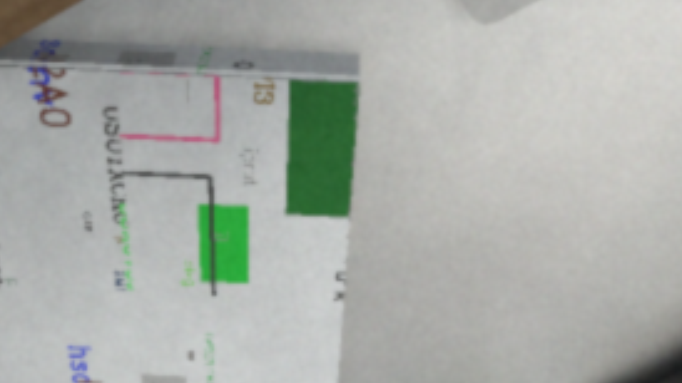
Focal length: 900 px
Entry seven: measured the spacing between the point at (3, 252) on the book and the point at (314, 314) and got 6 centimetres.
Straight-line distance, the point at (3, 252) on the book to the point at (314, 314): 6 centimetres.
